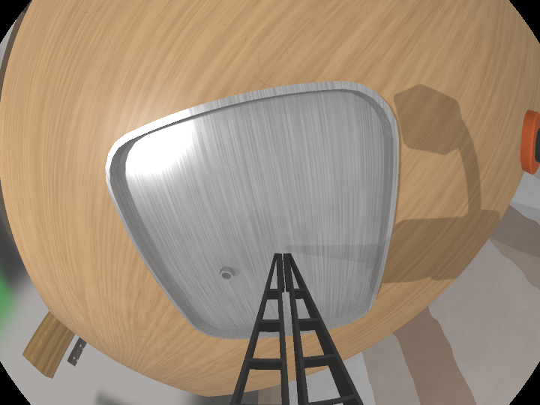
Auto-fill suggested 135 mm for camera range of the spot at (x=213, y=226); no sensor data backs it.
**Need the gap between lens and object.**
Approx. 119 mm.

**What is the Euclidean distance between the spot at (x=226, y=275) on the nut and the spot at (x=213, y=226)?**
Approx. 42 mm.

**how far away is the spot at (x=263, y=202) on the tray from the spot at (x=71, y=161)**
Approx. 165 mm.

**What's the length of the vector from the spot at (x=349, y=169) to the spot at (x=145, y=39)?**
Approx. 147 mm.

